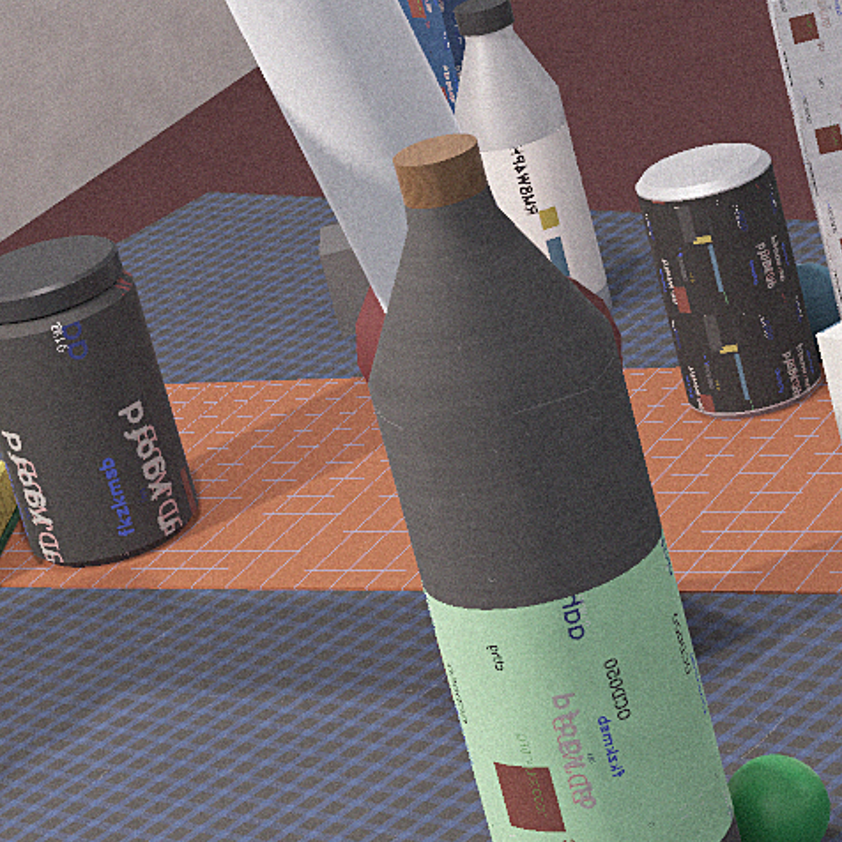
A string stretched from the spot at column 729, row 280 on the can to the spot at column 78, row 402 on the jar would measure 0.32 m.
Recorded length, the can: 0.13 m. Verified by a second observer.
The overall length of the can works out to 0.13 m.
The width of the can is 0.06 m.
